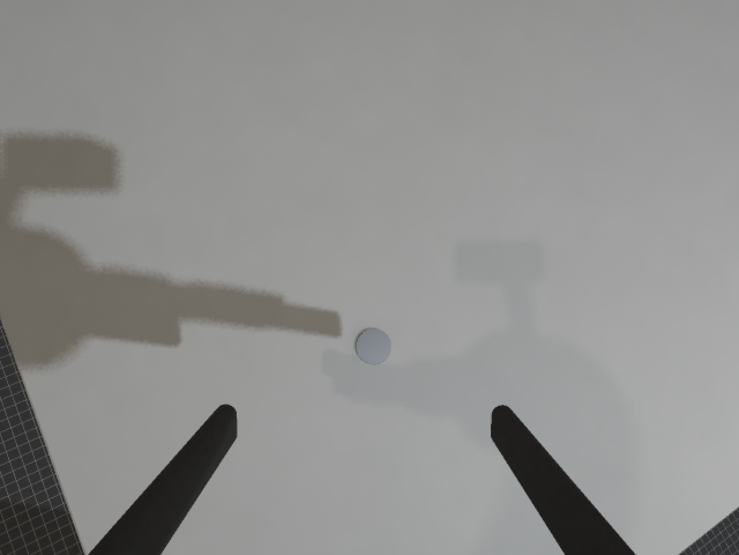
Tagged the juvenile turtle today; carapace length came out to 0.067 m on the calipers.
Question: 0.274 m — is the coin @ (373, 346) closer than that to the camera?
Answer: Yes.

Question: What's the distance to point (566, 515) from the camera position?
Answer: About 0.084 m.

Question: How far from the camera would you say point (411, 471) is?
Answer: About 0.228 m.

